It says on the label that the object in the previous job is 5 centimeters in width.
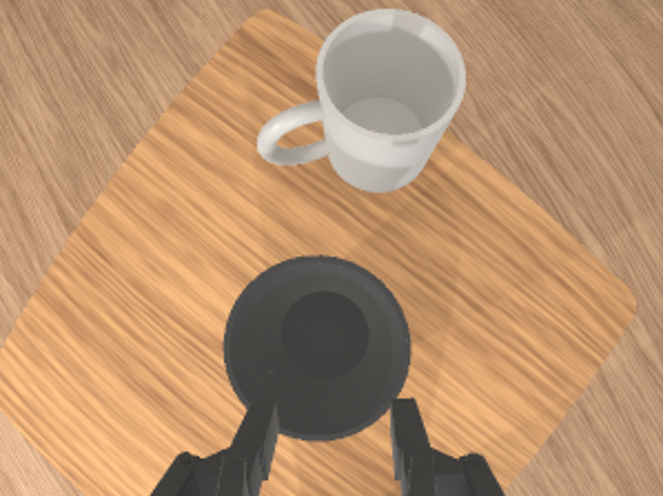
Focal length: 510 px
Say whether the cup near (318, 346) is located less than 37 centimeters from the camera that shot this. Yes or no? Yes.
